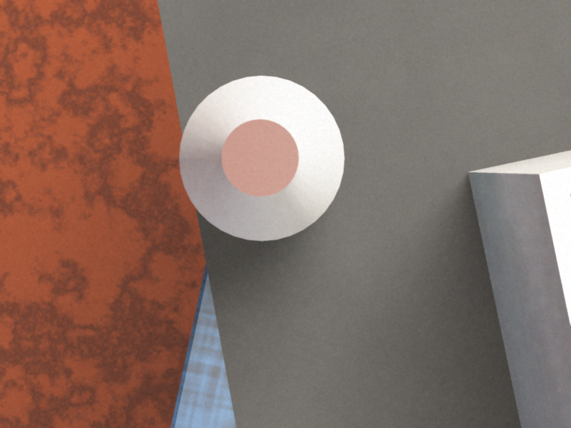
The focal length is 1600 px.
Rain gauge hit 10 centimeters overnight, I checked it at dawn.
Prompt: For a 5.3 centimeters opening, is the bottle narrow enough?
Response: no

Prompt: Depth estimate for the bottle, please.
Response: around 61.8 centimeters

